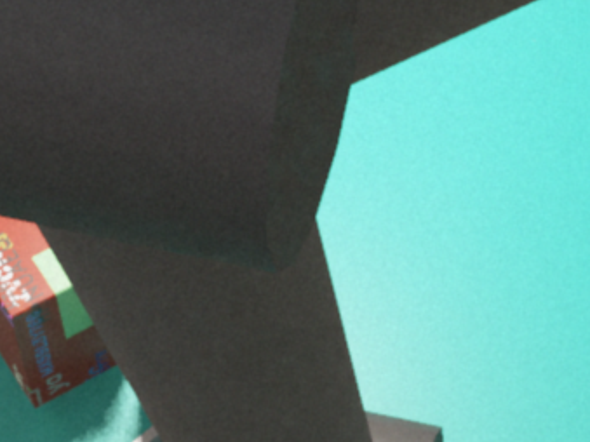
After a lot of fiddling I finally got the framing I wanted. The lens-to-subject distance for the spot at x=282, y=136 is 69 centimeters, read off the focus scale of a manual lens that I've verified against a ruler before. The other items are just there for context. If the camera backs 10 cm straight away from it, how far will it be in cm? Going by the figure you gave, it's 79 cm.
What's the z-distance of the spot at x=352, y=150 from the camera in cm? 182.1 cm.
